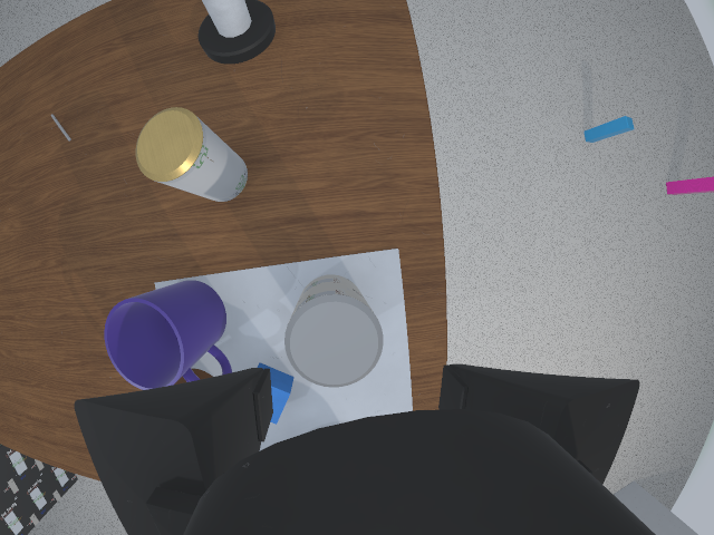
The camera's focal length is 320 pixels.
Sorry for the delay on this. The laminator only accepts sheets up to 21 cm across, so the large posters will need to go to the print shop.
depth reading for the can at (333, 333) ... 20.2 cm
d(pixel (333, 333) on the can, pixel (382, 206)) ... 16.4 cm
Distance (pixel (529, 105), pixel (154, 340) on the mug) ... 158 cm
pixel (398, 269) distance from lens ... 32.7 cm
